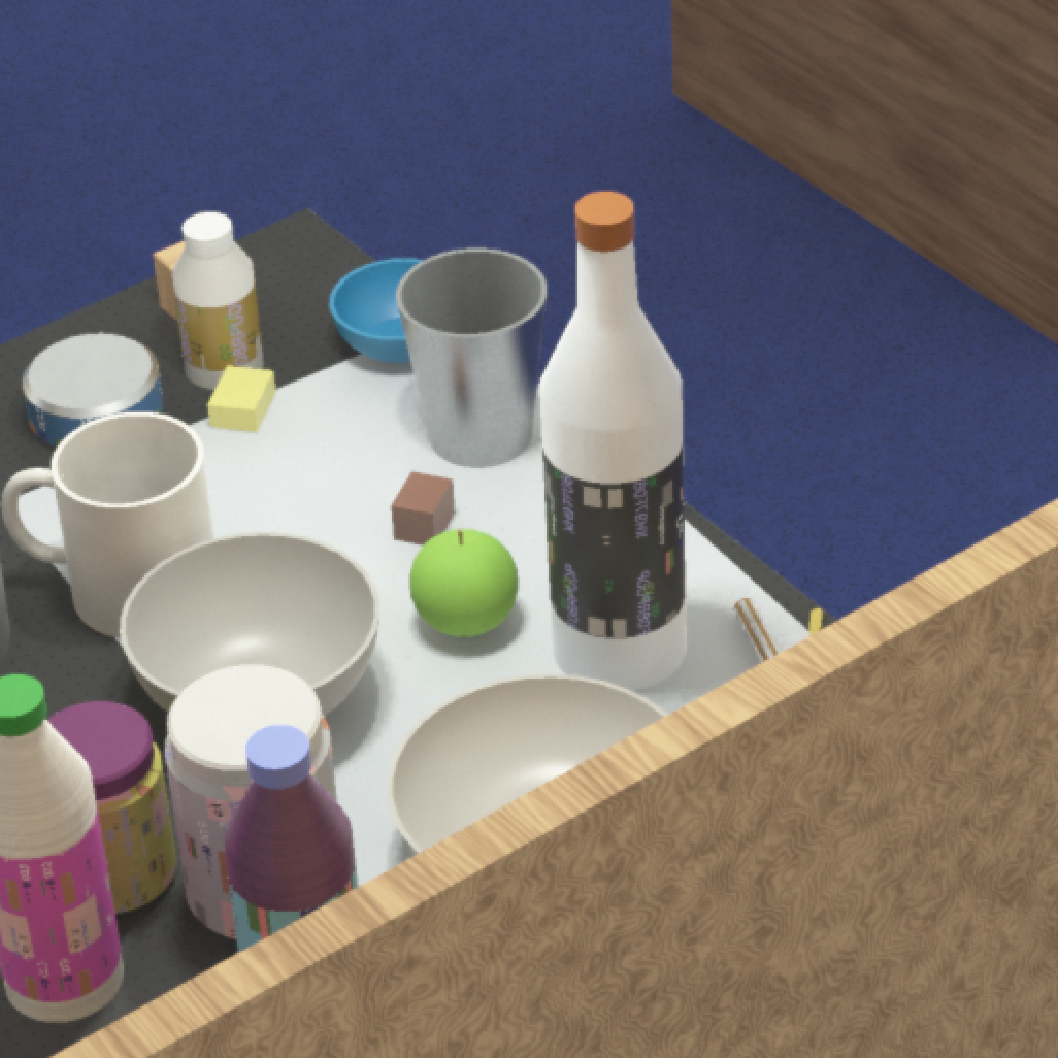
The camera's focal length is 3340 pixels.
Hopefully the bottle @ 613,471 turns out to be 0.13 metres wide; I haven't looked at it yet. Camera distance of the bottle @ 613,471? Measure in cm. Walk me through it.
Real size ≈ 7.3 cm
Edges: (543, 443), (681, 439)
Apparent size = √((681 − 543)² + (443 − 439)²) = 138 px
Depth = focal length × real size ÷ apparent size = 3340 × 7.3 ÷ 138 = 176.7 cm
